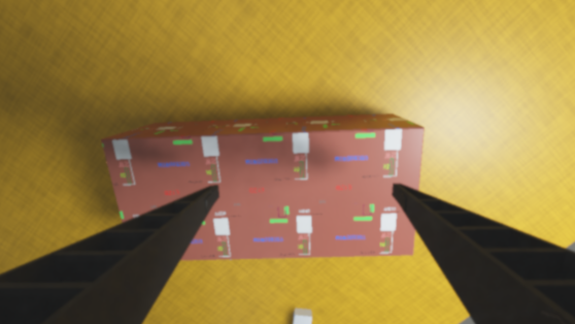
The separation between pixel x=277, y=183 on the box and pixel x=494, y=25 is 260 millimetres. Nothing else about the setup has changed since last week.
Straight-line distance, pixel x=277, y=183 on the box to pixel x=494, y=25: 260 millimetres.
